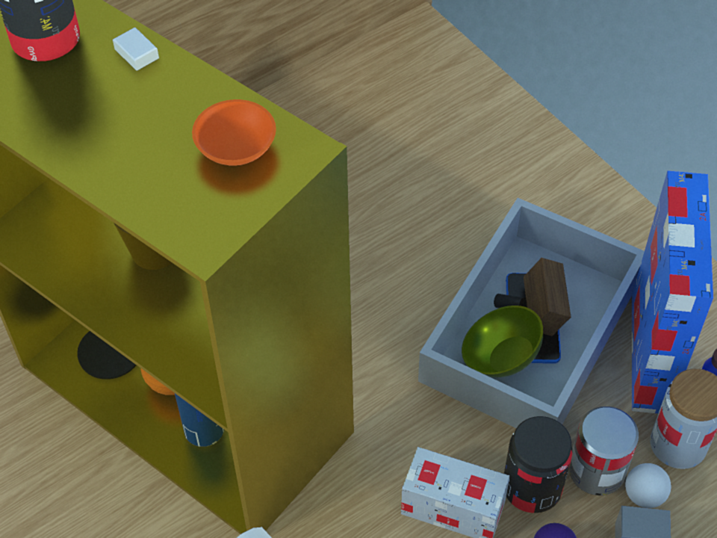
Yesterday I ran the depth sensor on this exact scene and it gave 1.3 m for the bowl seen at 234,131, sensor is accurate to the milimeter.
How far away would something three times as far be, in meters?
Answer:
3.9 m
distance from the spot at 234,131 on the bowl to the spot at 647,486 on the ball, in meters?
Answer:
0.74 m
